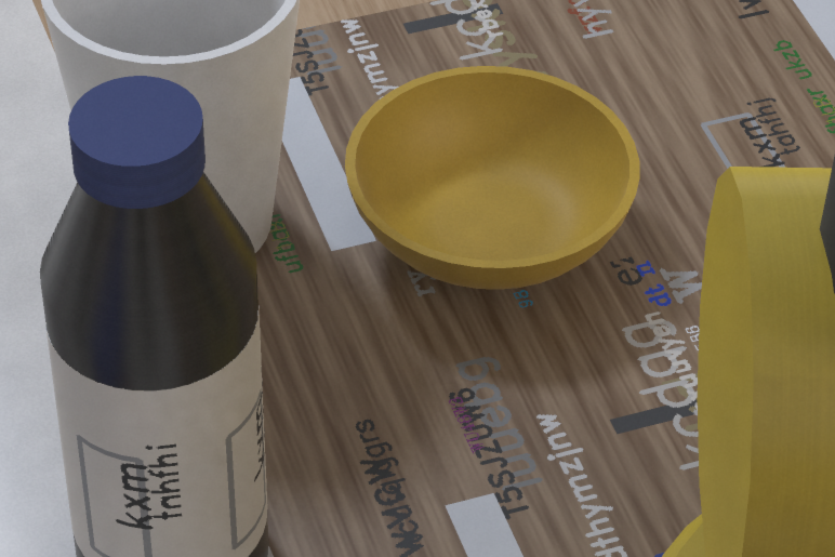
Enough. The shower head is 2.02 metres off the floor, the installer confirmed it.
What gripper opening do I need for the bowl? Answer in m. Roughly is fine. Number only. 0.08
